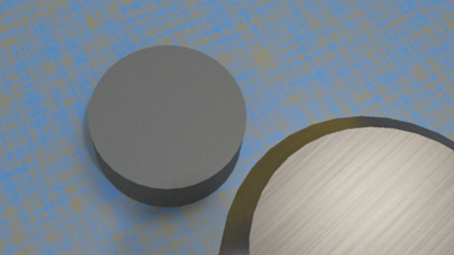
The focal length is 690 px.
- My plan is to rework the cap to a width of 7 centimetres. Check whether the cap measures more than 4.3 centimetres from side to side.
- yes
